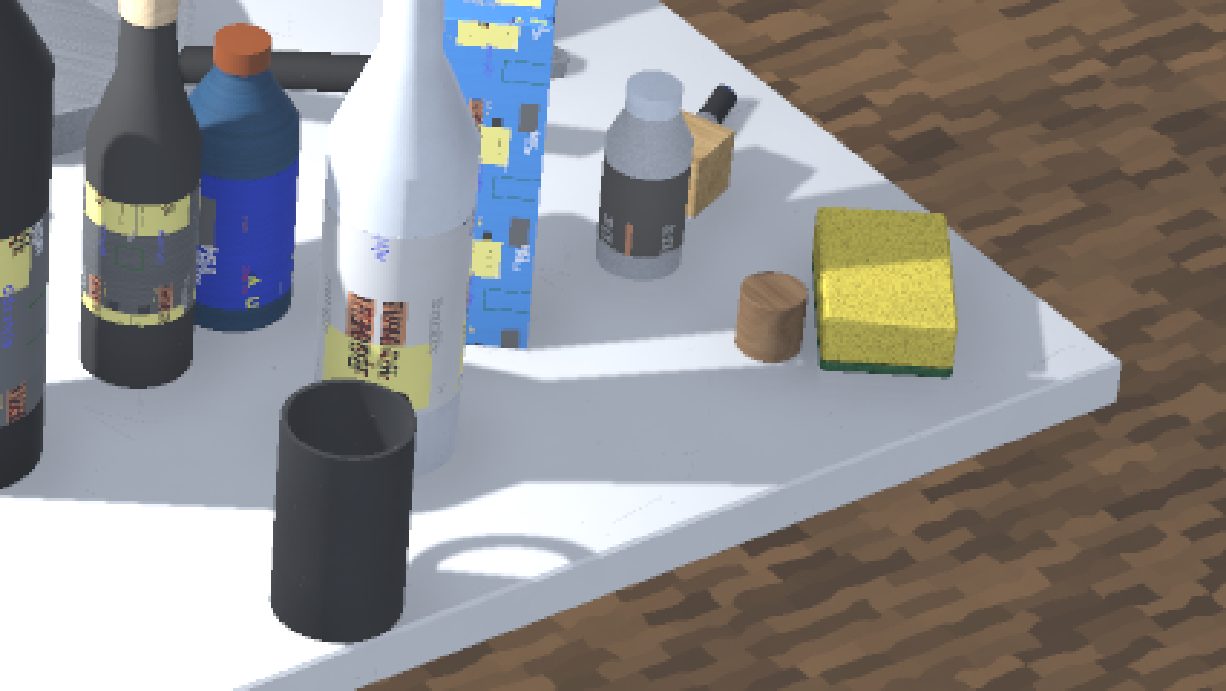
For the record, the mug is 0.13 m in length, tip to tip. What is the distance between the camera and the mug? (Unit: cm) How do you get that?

Real span ~ 13.0 cm (as stated)
Edges: (334, 641), (351, 380)
Span in pixels = sqrt((351 - 334)**2 + (641 - 380)**2) = 262 px
Focal length ~ 5670 px
Depth = focal length * real span / span in pixels = 5670 * 13.0 / 262 = 281.3 cm
